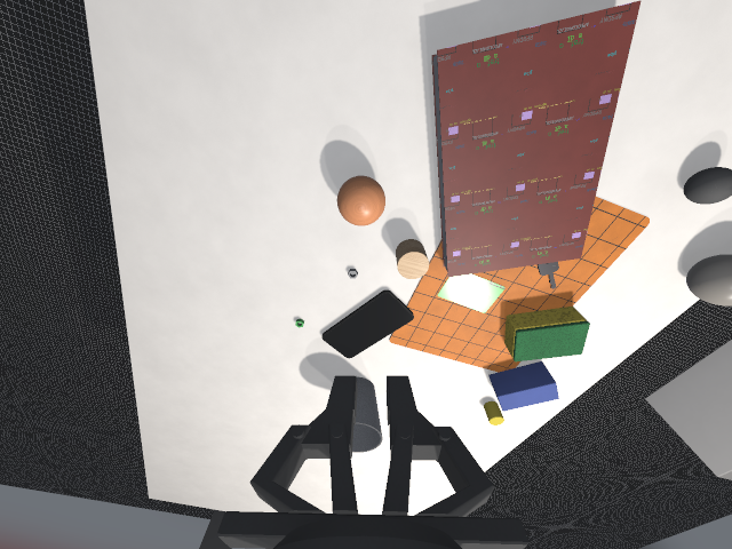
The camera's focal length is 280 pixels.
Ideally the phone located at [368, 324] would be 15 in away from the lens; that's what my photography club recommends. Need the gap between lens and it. The camera is 17.5 in from the phone located at [368, 324].
